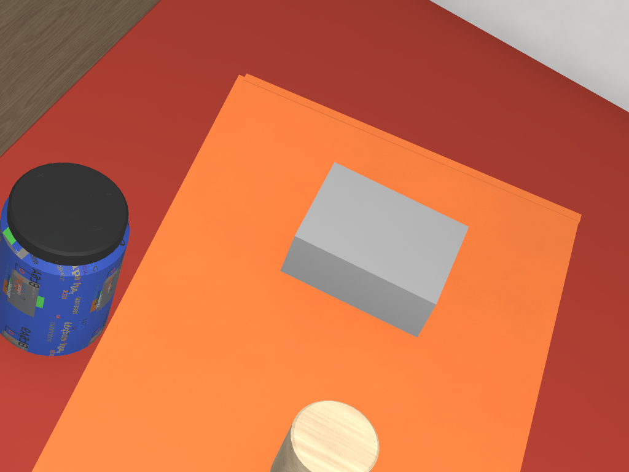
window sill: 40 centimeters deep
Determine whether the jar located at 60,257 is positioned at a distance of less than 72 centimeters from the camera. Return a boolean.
false
